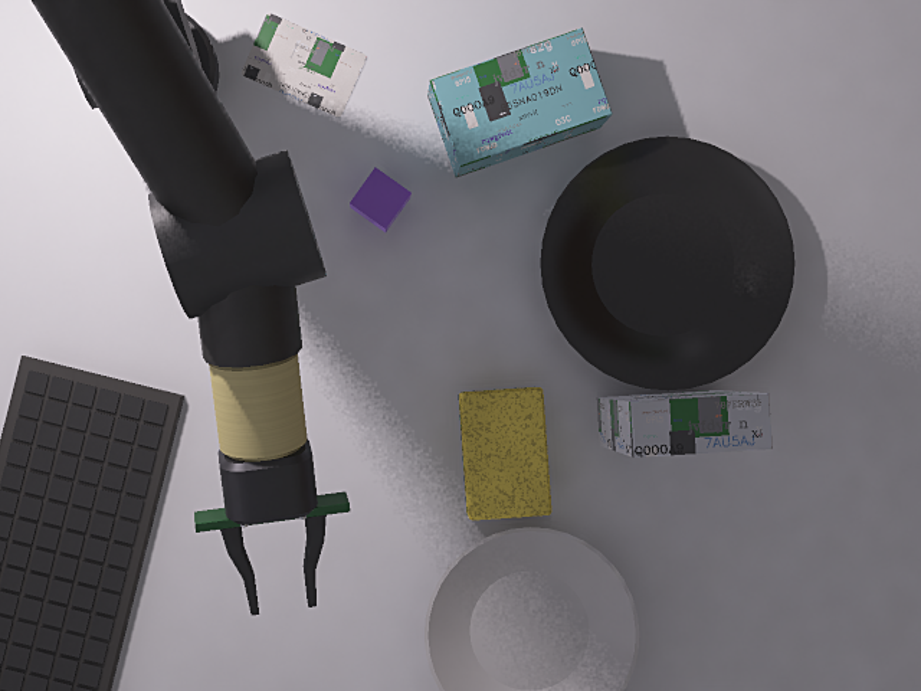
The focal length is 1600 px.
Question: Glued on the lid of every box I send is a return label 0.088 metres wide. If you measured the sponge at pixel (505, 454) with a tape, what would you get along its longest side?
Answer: 0.1 metres

